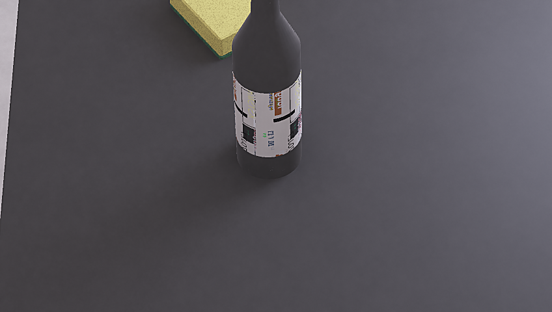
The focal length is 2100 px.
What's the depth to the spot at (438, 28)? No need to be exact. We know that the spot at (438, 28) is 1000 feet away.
About 8 feet, going by the photo. Is 1000 feet a typo?

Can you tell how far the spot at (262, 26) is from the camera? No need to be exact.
About 7 feet

